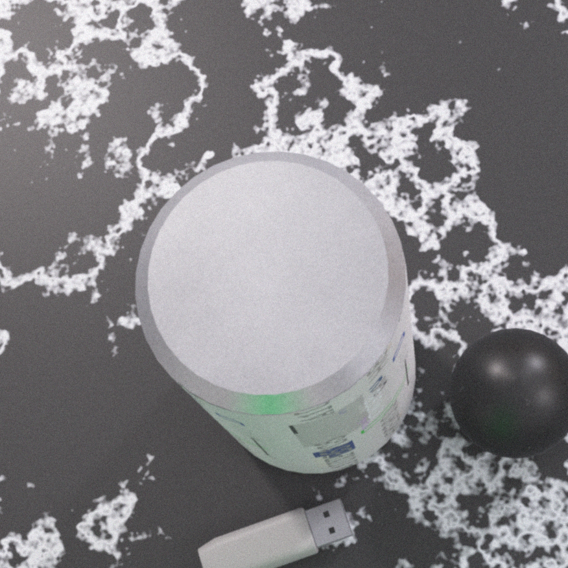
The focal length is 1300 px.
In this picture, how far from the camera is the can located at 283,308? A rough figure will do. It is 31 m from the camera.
I think there's been a mix-up: it looks like 31 centimeters, not 31 m.

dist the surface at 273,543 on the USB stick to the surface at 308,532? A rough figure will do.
Approx. 1 centimeter

